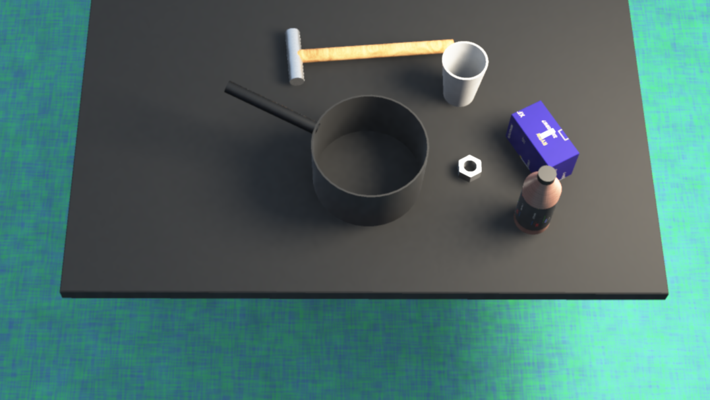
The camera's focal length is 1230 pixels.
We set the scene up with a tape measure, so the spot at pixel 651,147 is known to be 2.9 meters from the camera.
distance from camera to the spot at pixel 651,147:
2.9 meters
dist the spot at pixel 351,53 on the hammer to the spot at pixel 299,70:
0.1 meters
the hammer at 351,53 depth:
2.25 meters
